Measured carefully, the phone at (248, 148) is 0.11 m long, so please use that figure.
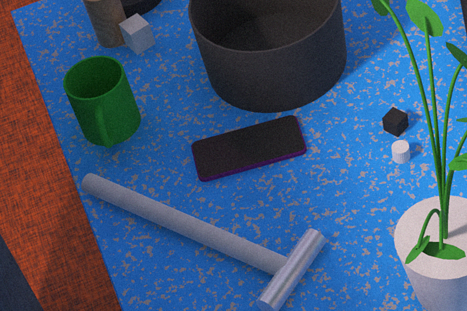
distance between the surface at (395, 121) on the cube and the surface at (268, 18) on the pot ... 0.23 m
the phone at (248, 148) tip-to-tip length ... 0.11 m
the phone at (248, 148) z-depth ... 1.11 m
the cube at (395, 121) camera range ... 1.09 m
